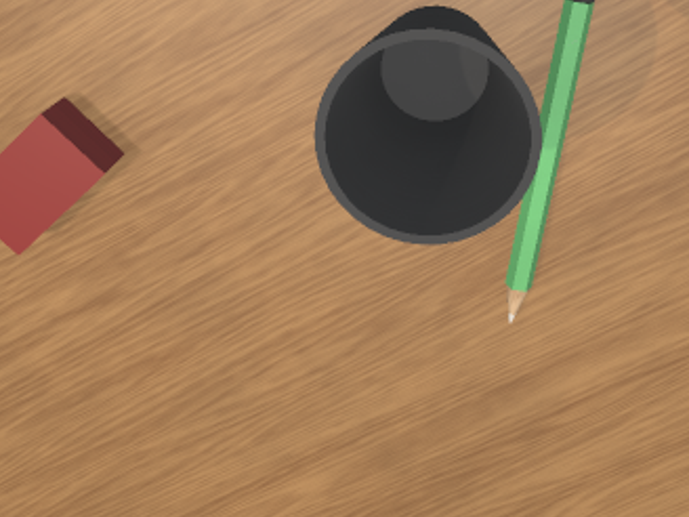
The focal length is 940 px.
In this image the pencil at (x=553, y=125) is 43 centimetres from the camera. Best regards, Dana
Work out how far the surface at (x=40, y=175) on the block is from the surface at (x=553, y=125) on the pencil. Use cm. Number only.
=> 24.3
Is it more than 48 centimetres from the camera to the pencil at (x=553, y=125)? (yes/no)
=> No
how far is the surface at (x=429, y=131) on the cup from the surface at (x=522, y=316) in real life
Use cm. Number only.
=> 11.9
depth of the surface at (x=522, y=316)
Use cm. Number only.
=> 49
